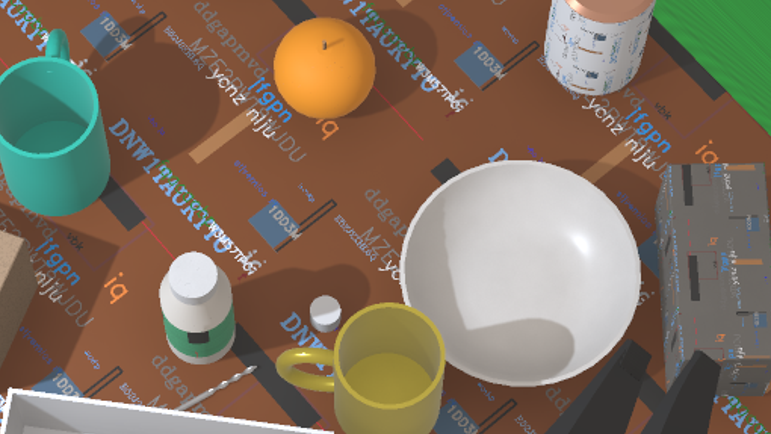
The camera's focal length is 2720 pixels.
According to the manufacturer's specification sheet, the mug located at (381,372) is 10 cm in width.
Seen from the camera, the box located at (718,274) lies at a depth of 199 cm.
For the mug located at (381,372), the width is 10 cm.
